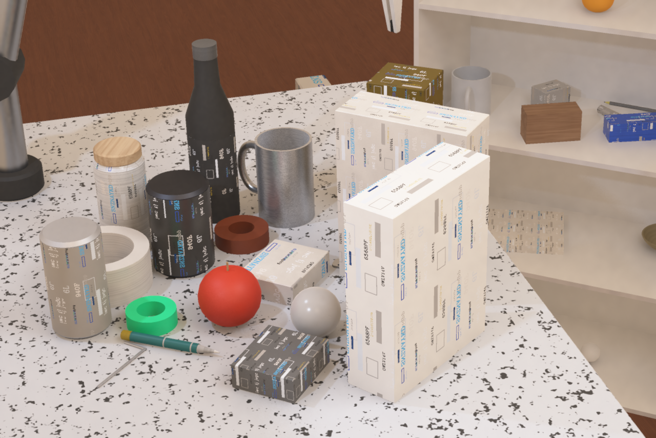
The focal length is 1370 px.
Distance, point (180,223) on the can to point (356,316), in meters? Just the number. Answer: 0.3
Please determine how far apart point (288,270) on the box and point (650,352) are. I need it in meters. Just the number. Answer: 1.67
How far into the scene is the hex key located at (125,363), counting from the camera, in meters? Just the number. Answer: 1.46
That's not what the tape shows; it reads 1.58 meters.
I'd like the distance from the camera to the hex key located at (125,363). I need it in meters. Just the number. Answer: 1.58
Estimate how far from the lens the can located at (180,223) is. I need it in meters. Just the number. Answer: 1.71
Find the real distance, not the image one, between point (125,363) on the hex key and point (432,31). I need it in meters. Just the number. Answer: 1.59
